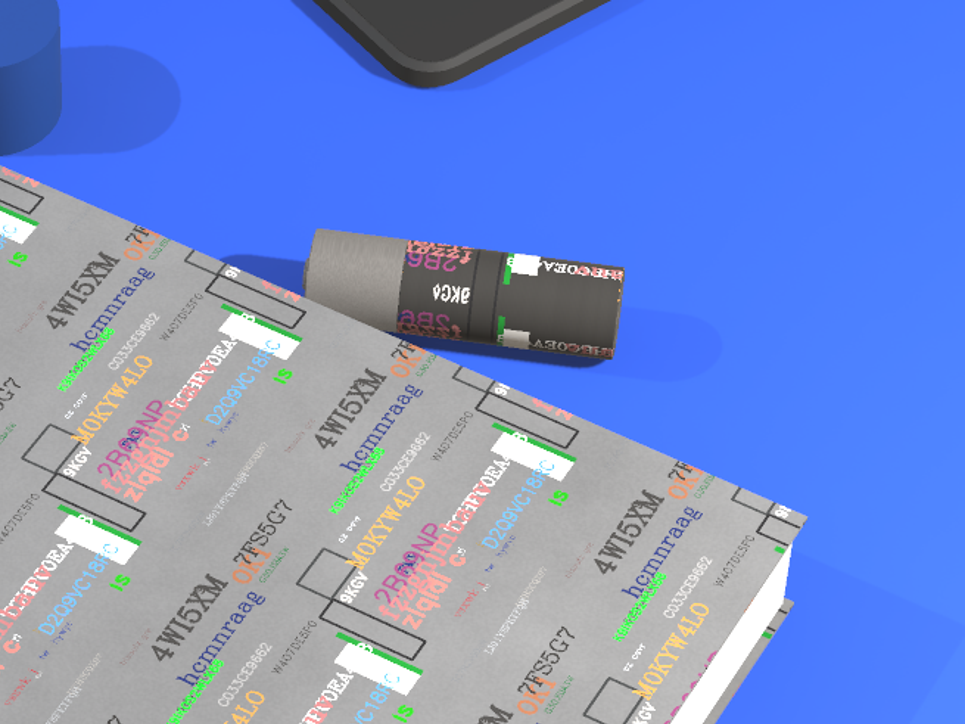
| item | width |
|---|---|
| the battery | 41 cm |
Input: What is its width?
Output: I think there's been a mix-up: it looks like 2.1 cm, not 41 cm.
